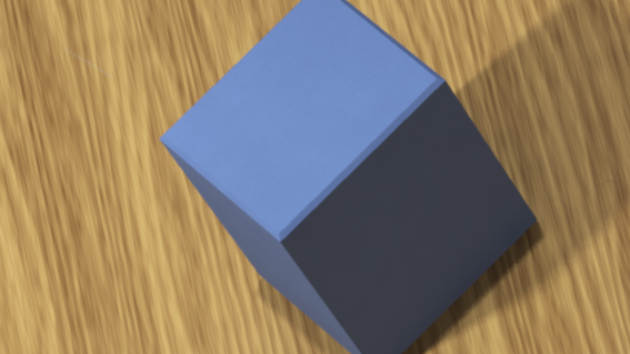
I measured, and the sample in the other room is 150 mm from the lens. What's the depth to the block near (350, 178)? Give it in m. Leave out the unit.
1.61
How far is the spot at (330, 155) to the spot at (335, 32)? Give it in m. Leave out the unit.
0.04
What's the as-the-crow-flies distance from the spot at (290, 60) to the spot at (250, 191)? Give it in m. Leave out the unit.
0.04
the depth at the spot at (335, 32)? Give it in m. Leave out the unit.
1.63
